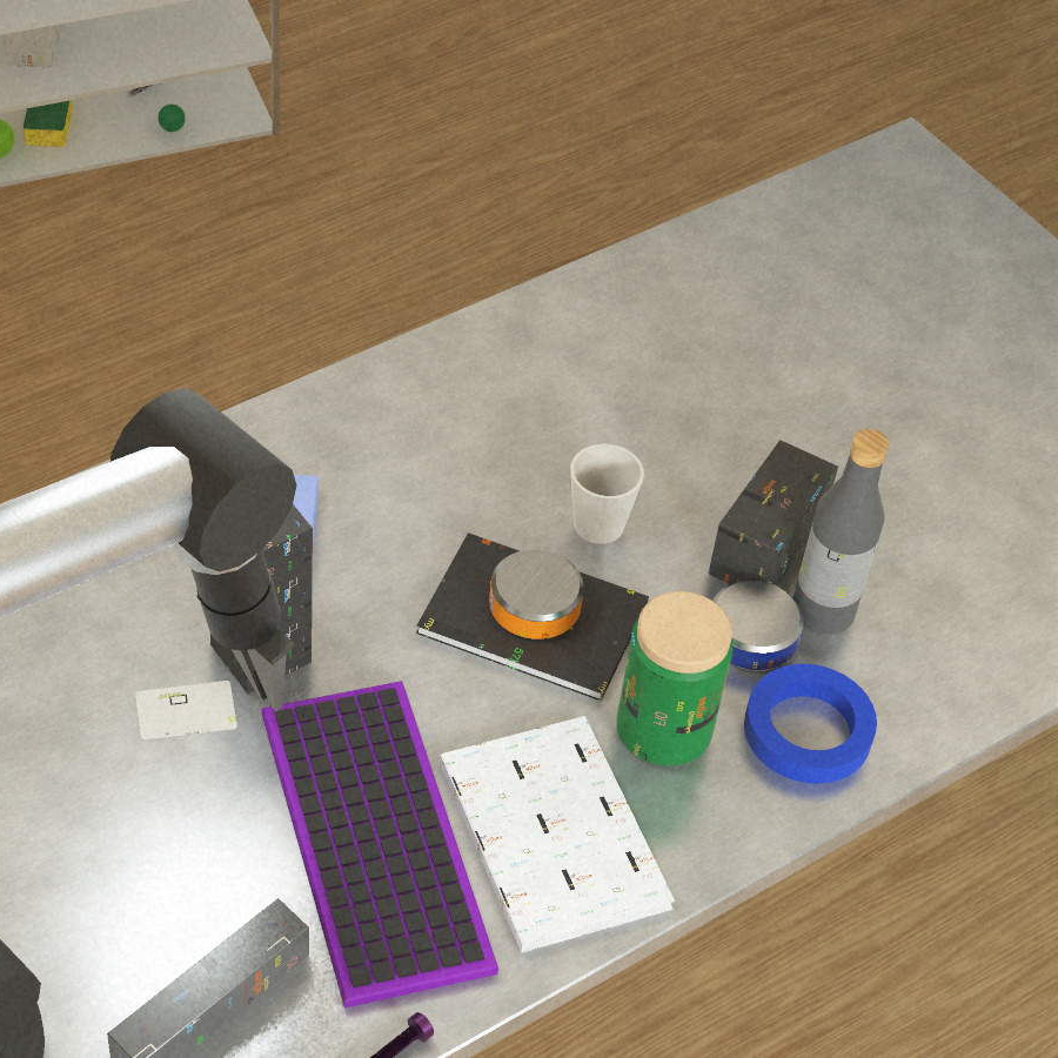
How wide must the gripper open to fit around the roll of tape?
Roughly 0.11 m.
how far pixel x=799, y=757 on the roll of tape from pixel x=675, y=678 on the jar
approx 0.16 m
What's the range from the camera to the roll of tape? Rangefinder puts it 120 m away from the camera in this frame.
Roughly 1.98 m. The 120 m figure must have the wrong number or unit.
